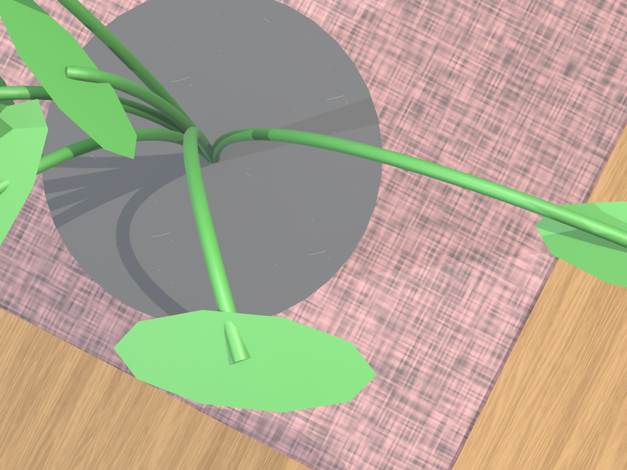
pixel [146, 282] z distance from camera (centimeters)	67.6
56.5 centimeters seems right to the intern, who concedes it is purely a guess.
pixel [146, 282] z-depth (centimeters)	67.6
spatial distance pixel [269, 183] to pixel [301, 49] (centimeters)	5.4
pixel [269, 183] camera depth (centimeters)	67.9
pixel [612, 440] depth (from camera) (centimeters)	139.4
